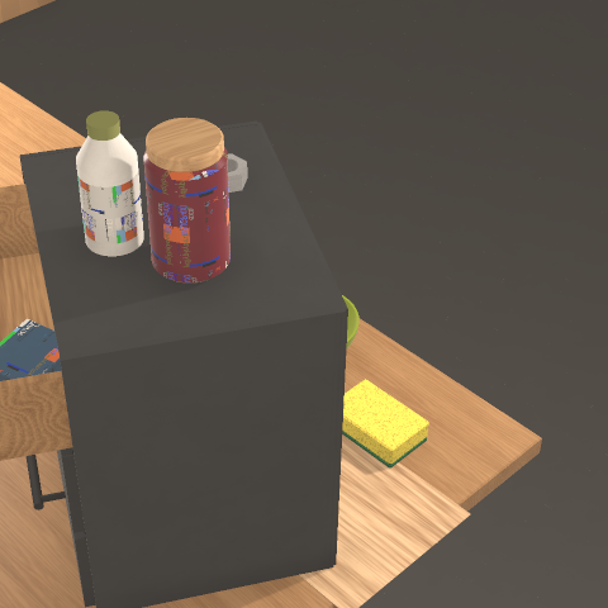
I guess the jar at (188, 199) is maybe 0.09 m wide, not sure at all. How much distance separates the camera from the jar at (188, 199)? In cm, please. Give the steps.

Physical span ~ 7.2 cm
Edges: (147, 202), (228, 199)
Span in the image = sqrt((228 - 147)**2 + (202 - 199)**2) = 81 px
Focal length ~ 1300 px
Depth = focal length * physical span / span in the image = 1300 * 7.2 / 81 = 115.6 cm
